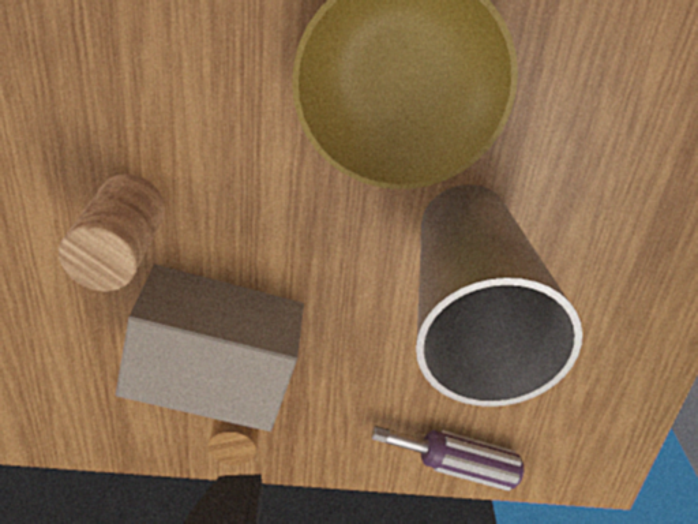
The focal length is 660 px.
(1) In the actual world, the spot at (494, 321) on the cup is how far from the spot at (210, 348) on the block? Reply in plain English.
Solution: Approximately 15.8 centimeters.
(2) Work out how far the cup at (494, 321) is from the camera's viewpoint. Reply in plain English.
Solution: Depth: 35.6 centimeters.
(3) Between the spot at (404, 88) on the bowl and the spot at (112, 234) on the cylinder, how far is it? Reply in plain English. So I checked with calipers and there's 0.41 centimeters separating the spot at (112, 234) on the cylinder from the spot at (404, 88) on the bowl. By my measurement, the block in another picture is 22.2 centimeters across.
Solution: Roughly 16.5 centimeters. The 0.41 centimeters figure must have the wrong number or unit.
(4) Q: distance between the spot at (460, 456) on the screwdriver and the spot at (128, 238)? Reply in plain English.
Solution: My estimate is 27.4 centimeters.
